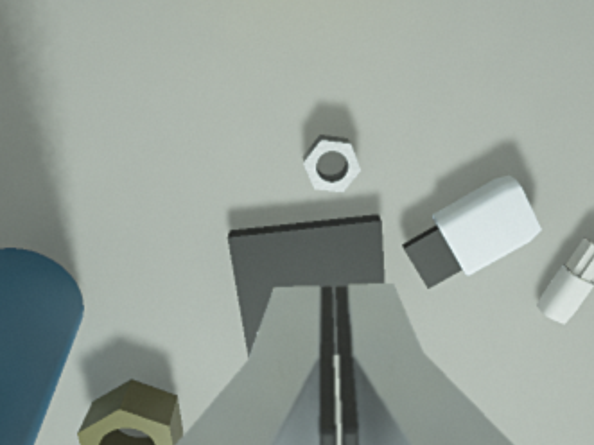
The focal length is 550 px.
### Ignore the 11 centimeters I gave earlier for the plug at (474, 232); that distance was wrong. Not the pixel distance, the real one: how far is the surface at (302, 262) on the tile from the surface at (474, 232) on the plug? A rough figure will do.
7 centimeters

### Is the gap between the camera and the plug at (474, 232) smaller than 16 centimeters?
nope

